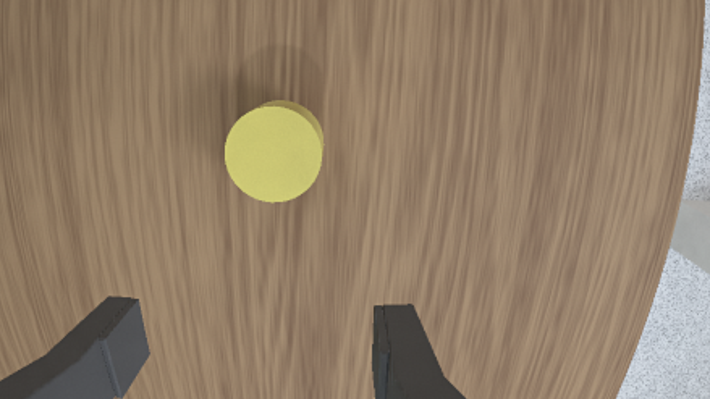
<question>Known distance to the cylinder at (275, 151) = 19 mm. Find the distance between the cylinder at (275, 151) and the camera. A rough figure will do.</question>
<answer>It looks closer to 19 centimetres, so I'd double-check that 19 mm.</answer>
